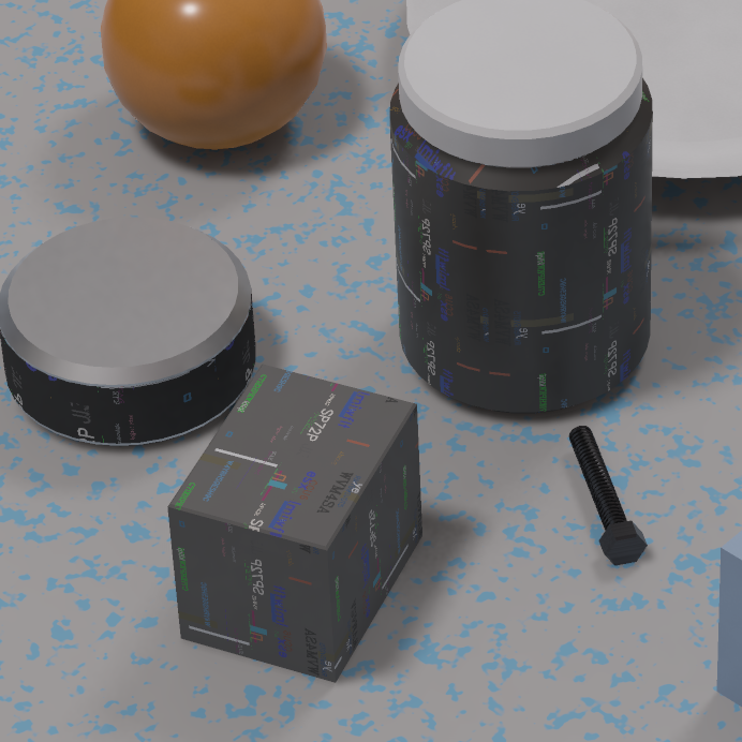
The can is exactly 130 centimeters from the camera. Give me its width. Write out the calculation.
Depth = 130.0 cm (given)
Edges: (1, 347), (252, 315)
Size in pixels = √((252 - 1)² + (347 - 315)²) = 253 px
Focal length ≈ 3940 px
Physical size = depth · size in pixels / focal length = 130.0 · 253 / 3940 = 8.3 cm
